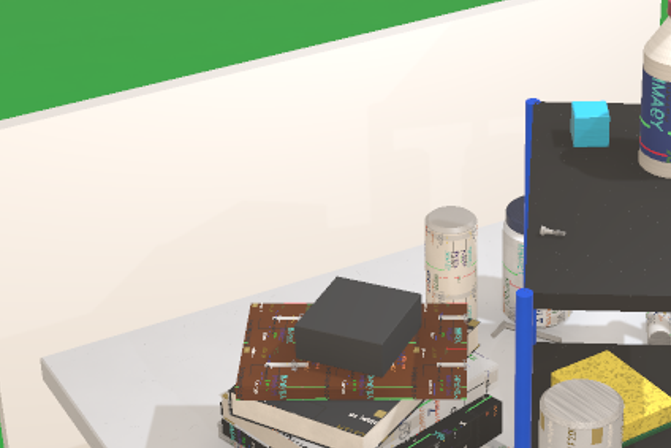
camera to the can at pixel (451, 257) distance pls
1.97 meters
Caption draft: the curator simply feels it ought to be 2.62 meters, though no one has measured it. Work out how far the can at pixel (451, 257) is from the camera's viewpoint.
1.97 meters
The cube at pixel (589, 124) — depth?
1.76 meters
